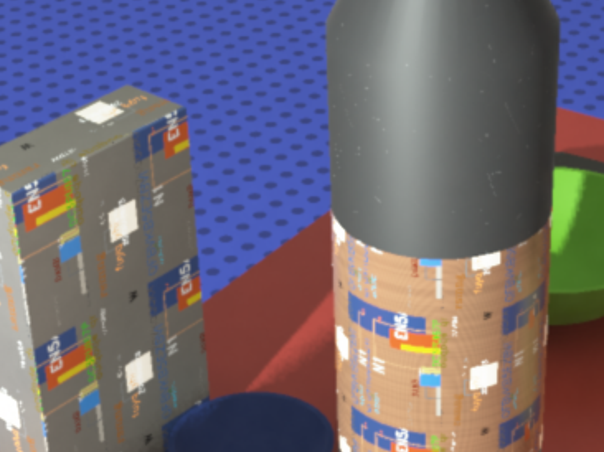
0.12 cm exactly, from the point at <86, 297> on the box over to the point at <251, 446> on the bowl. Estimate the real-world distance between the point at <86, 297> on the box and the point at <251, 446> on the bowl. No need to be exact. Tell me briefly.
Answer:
It looks closer to 0.12 m, so I'd double-check that 0.12 cm.
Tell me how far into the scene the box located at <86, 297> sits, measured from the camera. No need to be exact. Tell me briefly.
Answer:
It's 0.74 m away.
